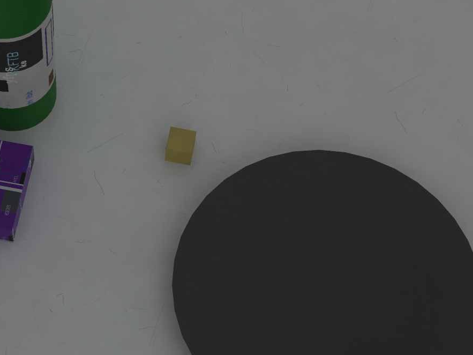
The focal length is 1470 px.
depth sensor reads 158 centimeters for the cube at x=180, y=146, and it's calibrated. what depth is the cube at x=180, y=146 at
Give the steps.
Depth ≈ 158.0 cm (from the question)
Answer: 158.0 cm
